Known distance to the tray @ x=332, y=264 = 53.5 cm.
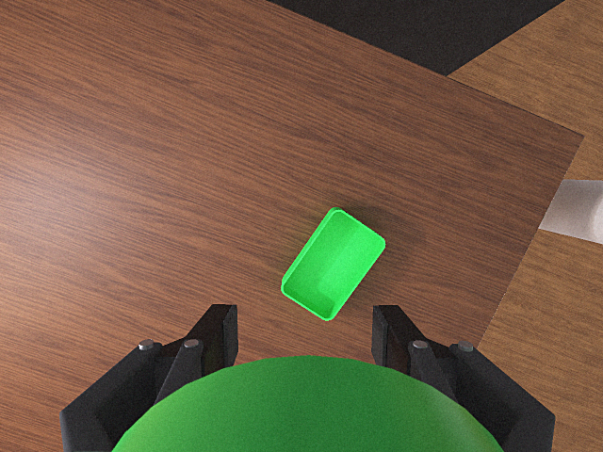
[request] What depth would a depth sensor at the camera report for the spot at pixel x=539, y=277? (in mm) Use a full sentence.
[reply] The spot at pixel x=539, y=277 is at a depth of 1495 mm.
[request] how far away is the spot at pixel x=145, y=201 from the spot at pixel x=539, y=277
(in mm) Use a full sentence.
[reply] As the crow flies, the spot at pixel x=539, y=277 to the spot at pixel x=145, y=201 is 1618 mm.
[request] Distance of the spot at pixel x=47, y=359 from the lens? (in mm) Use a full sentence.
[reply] Seen from the camera, the spot at pixel x=47, y=359 lies at a depth of 562 mm.
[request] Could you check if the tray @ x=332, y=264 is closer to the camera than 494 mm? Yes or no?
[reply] no
